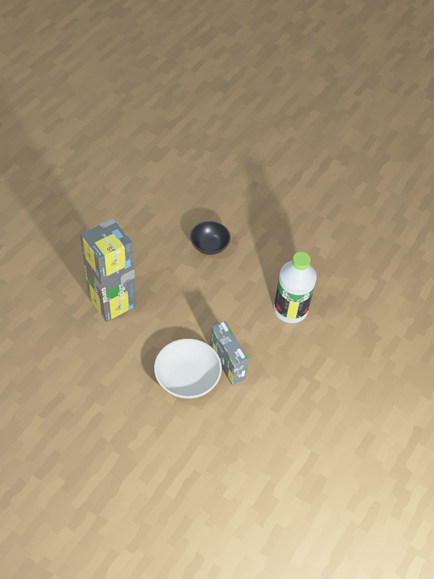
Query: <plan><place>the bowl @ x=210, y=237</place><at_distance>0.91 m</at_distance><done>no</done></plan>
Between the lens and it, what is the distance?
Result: 1.61 m
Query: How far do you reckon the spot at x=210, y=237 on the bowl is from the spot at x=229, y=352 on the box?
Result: 0.32 m
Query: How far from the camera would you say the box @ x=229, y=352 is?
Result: 1.38 m
